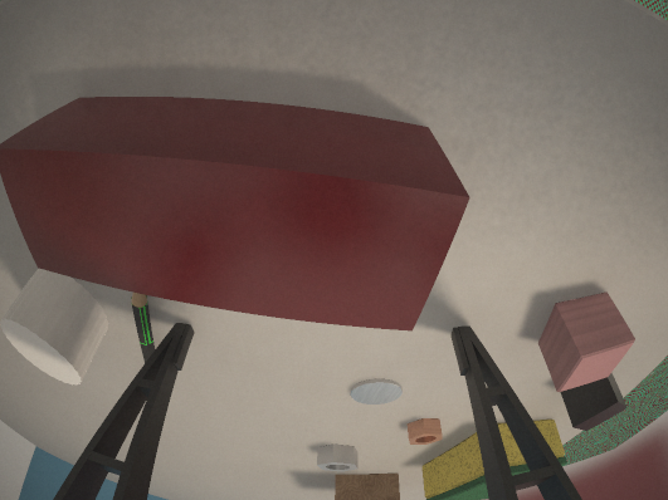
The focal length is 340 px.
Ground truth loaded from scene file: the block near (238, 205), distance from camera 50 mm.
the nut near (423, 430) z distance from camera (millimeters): 167
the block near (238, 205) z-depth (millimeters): 50
